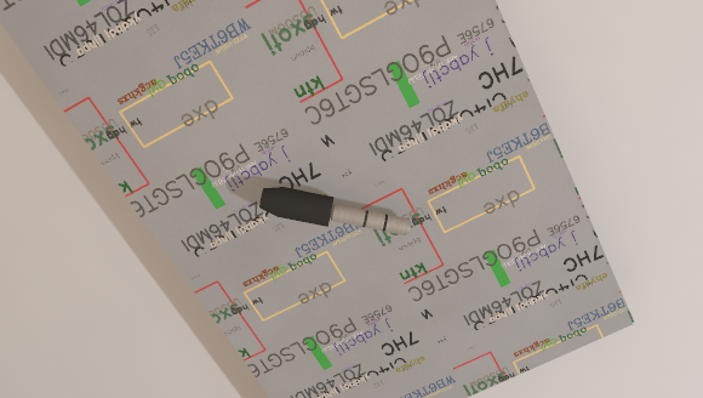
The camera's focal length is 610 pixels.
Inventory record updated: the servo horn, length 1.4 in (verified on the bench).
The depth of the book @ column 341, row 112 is 8.6 in.
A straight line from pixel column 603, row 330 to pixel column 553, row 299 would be 1.1 in long.
